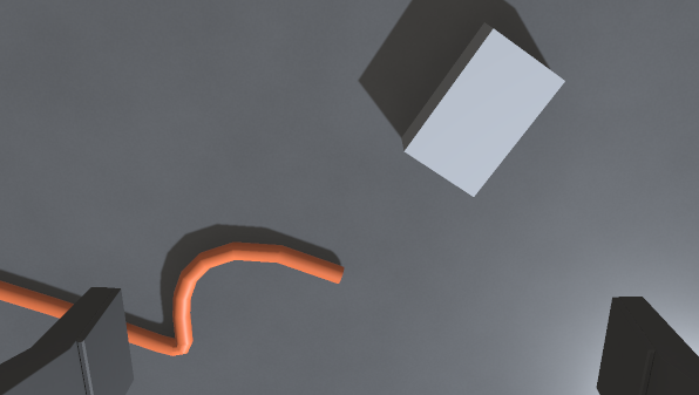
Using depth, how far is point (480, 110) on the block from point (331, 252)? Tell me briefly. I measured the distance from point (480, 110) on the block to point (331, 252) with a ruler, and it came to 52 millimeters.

It comes to 52 millimeters.

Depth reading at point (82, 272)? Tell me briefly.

The depth is 169 millimeters.

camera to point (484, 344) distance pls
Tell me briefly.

The camera is 175 millimeters from point (484, 344).

